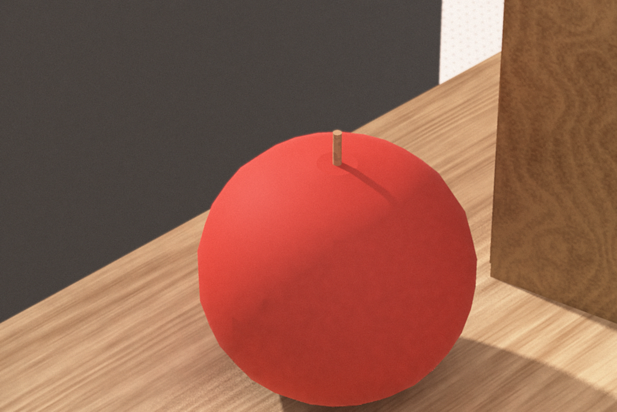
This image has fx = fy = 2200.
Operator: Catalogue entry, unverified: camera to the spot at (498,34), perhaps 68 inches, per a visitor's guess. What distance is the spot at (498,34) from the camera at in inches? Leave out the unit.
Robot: 87.3
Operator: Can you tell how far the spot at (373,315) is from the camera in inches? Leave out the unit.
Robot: 23.2
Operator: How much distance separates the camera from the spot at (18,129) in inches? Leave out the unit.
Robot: 39.5
